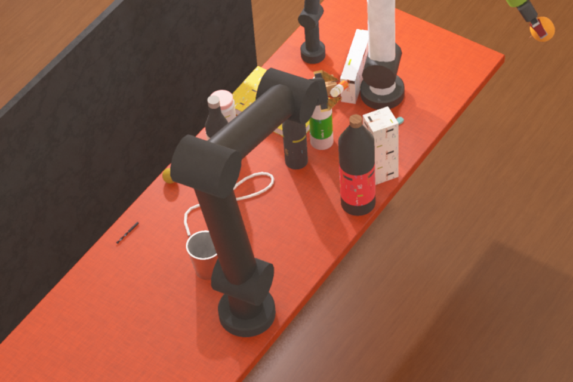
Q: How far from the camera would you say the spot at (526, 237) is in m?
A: 4.92 m
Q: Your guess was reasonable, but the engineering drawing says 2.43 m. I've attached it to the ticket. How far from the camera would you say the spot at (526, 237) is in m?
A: 2.43 m
